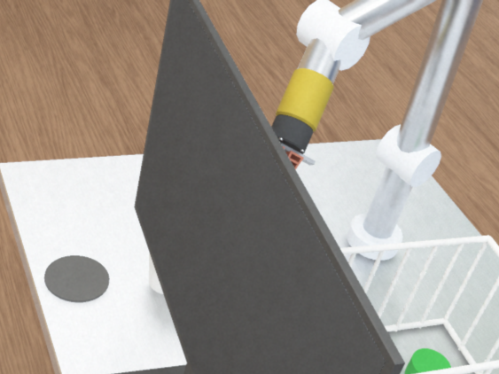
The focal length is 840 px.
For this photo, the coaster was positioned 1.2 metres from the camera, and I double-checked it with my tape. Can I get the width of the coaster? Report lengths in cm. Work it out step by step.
Distance ≈ 120.0 cm (as stated)
Endpoints: (44, 278), (109, 278)
Span in the image = 109 - 44 = 65 px
Actual span = distance · span in the image / focal length = 120.0 · 65 / 840 = 9.3 cm
